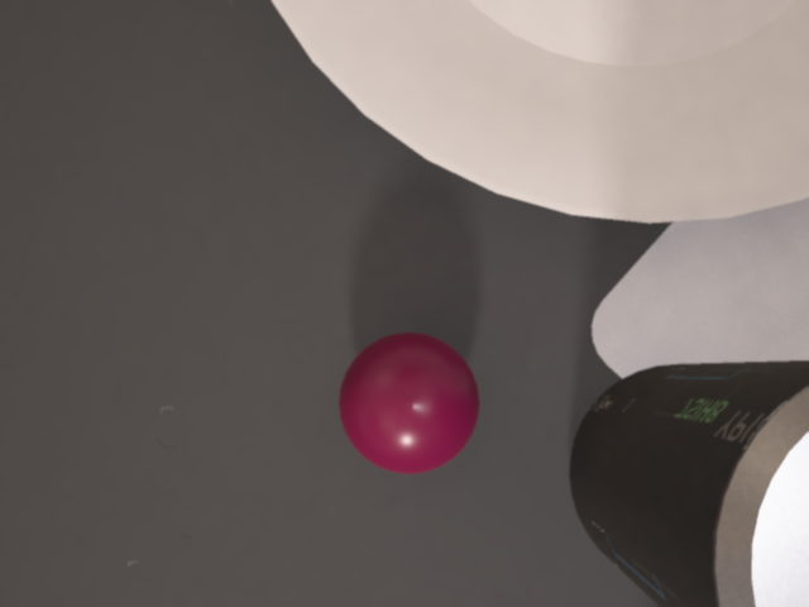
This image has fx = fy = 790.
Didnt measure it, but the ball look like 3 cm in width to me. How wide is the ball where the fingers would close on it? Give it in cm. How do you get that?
Distance from the camera ≈ 21.6 cm
Endpoints: (339, 403), (478, 403)
Span in the image = 478 − 339 = 139 px
Physical span = distance from the camera × span in the image ÷ focal length = 21.6 × 139 ÷ 790 = 3.8 cm
